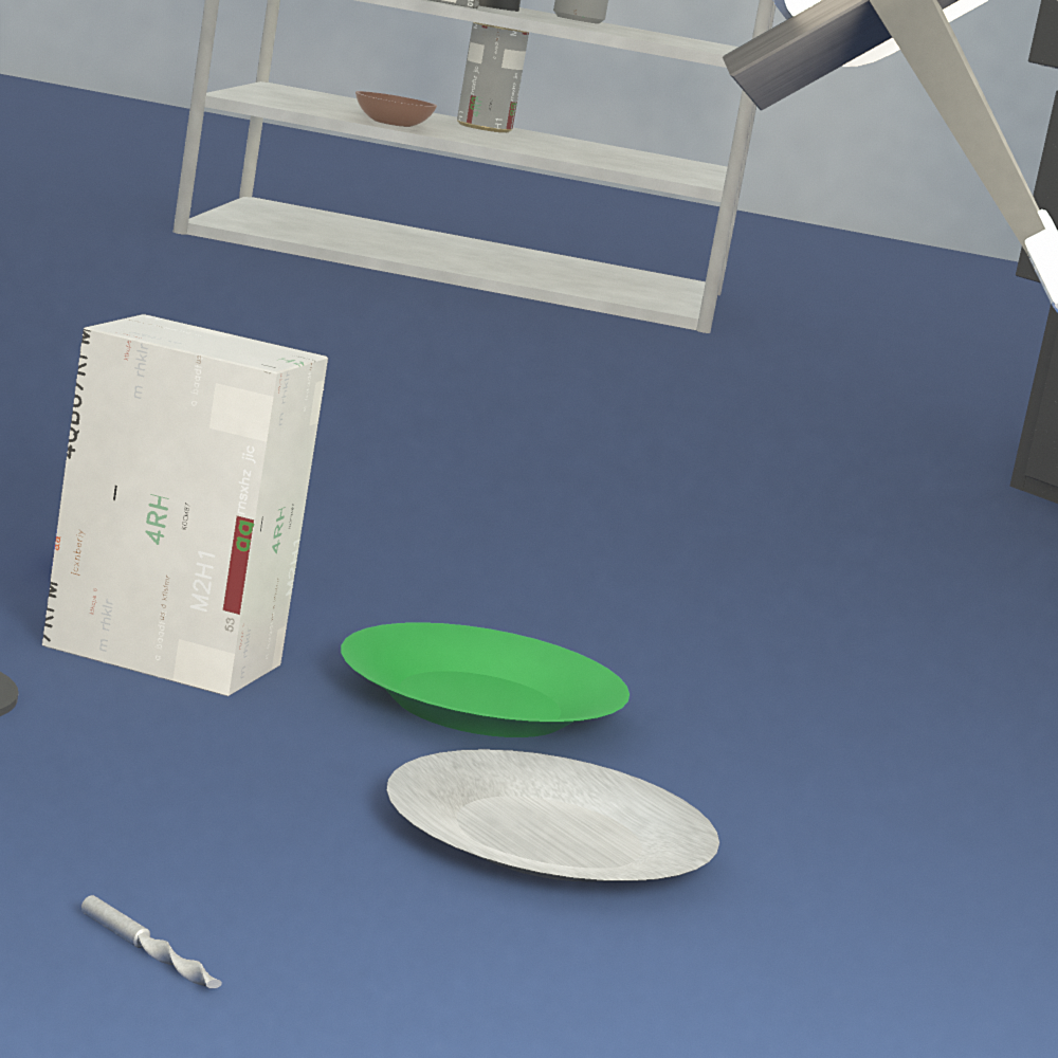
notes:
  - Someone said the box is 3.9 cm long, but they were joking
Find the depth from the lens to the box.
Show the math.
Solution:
True size ≈ 17.6 cm
Opposite edges: (154, 675), (207, 329)
Apparent size = √((207 - 154)² + (675 - 329)²) = 350 px
Focal length ≈ 2460 px
Depth = focal length · true size / apparent size = 2460 · 17.6 / 350 = 123.7 cm
